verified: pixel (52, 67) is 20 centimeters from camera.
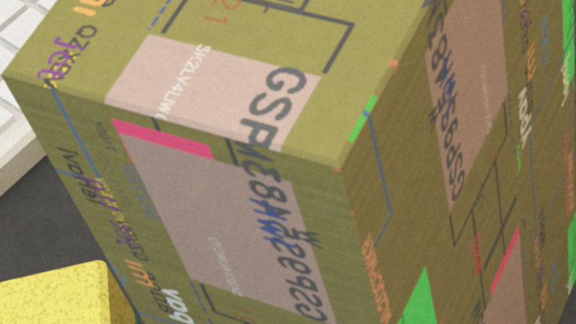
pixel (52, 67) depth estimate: 20 centimeters.
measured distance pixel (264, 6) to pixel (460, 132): 4.8 centimeters.
